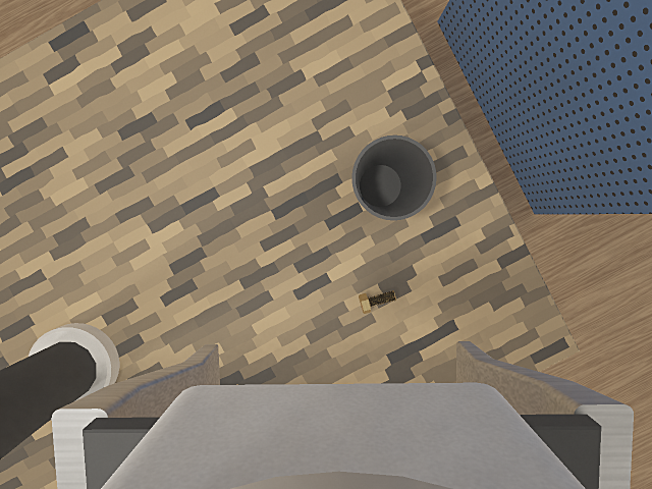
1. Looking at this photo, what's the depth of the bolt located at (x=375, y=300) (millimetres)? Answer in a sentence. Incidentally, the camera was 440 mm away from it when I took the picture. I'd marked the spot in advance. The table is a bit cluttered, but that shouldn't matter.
The depth of the bolt located at (x=375, y=300) is 440 mm.
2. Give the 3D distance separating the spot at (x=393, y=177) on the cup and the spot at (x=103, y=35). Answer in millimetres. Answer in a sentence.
From the spot at (x=393, y=177) on the cup to the spot at (x=103, y=35) it is 348 mm.
